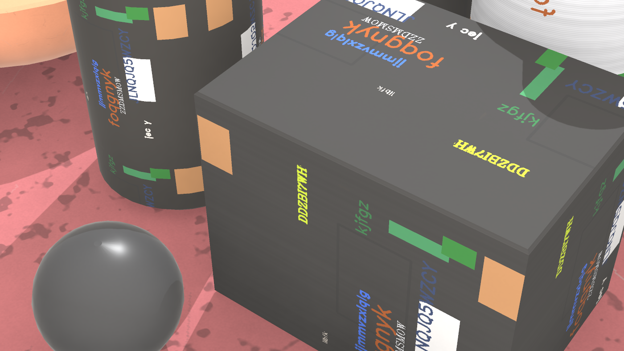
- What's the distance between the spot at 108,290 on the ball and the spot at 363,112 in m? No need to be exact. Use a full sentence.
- Taking depth into account, the spot at 108,290 on the ball and the spot at 363,112 are 0.08m apart.
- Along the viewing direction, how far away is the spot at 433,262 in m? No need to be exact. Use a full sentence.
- The depth of the spot at 433,262 is 0.25m.
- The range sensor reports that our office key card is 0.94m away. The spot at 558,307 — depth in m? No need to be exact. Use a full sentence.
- The spot at 558,307 has a depth from the camera of 0.28m.
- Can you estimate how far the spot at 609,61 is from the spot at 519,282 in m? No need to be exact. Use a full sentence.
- The distance from the spot at 519,282 to the spot at 609,61 is 0.1m.
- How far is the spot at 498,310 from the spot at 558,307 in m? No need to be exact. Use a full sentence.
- The distance from the spot at 498,310 to the spot at 558,307 is 0.04m.
